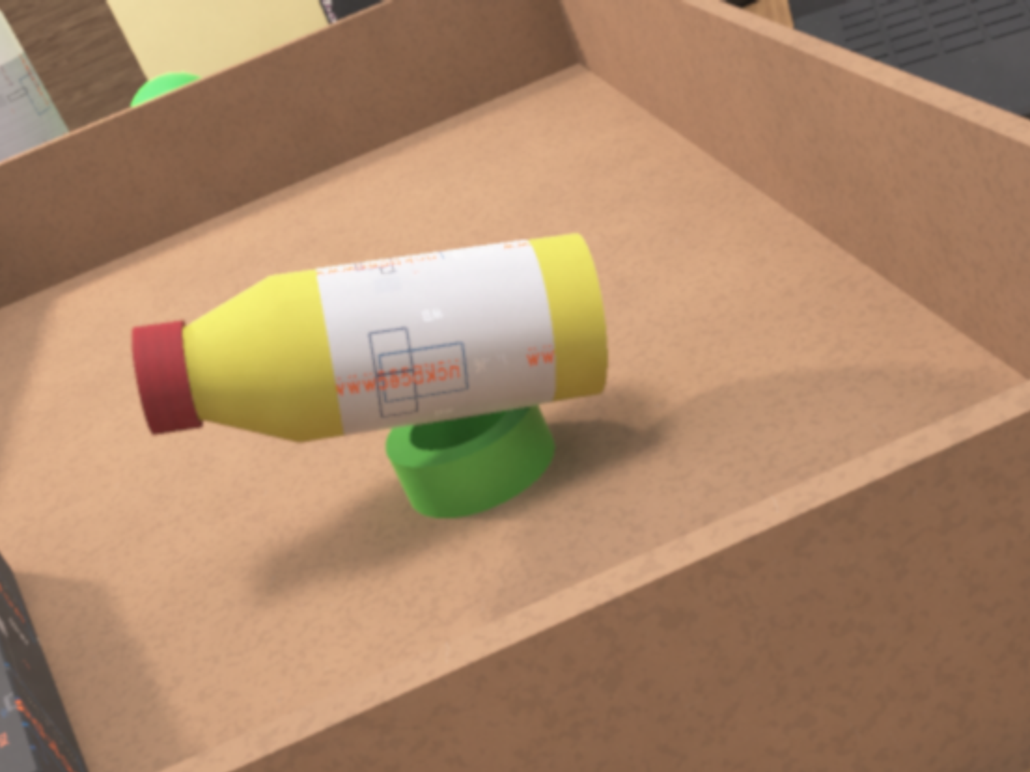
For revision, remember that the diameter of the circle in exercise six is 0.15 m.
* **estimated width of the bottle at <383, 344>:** 0.046 m
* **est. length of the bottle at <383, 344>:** 0.125 m
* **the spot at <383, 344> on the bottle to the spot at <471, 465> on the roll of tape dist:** 0.047 m
